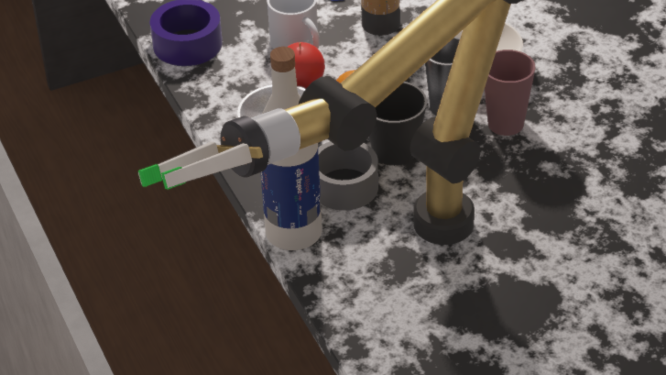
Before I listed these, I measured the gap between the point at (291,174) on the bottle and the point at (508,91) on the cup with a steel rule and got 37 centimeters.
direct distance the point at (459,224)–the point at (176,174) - 55 centimeters
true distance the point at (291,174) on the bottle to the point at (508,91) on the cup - 37 centimeters
